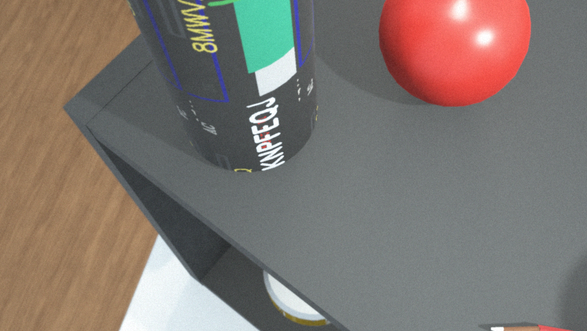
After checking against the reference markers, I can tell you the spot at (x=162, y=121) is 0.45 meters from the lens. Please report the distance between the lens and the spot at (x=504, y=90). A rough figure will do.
Depth: 0.45 meters.
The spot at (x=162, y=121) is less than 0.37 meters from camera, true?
no
